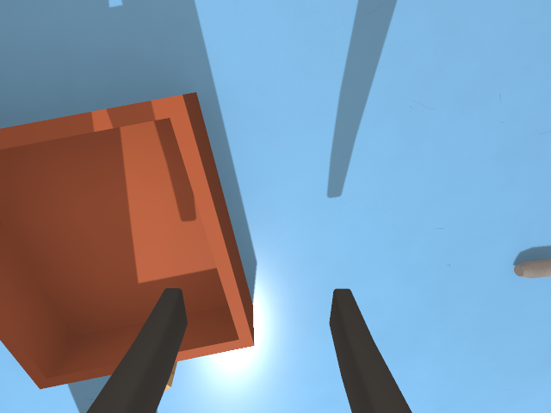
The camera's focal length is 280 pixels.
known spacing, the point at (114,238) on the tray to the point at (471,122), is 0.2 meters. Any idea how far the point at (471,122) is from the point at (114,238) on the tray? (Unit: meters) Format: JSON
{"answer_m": 0.2}
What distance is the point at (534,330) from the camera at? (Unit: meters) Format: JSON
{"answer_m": 0.221}
